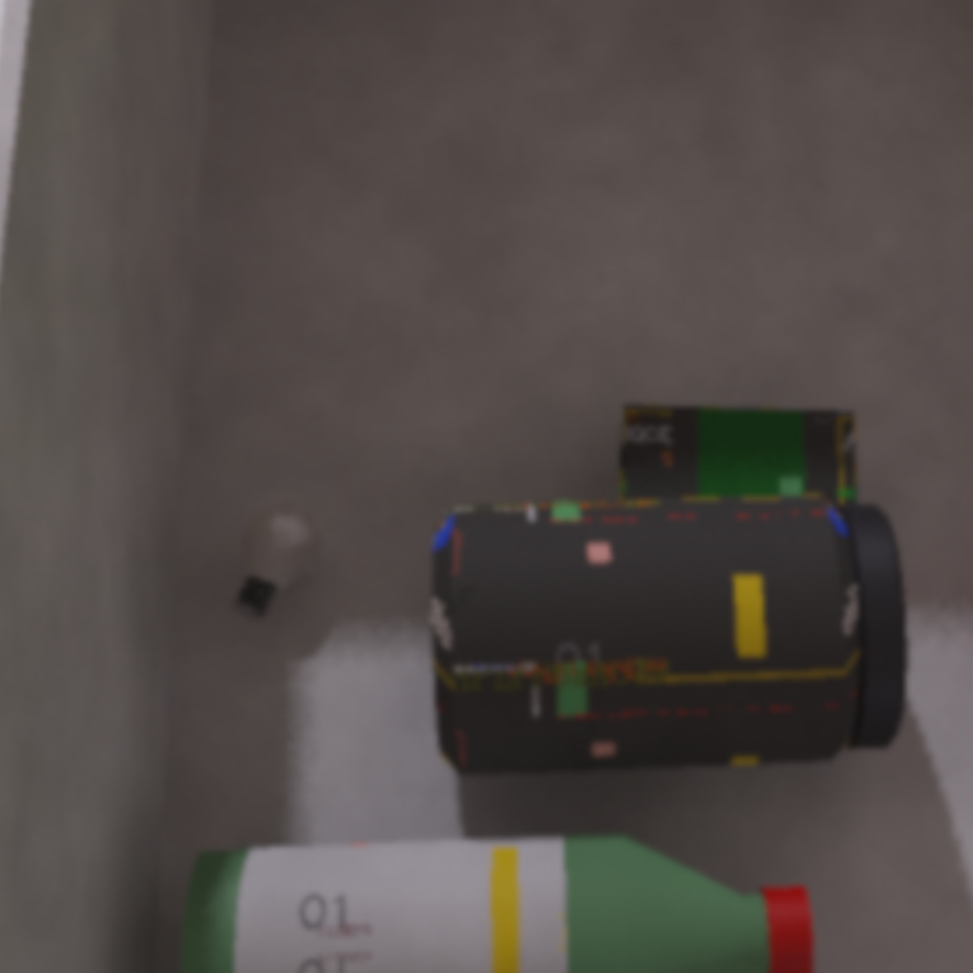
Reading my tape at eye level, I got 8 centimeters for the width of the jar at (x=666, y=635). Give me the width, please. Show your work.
Real size ~ 8.0 cm (given)
So the width is 8.0 cm.
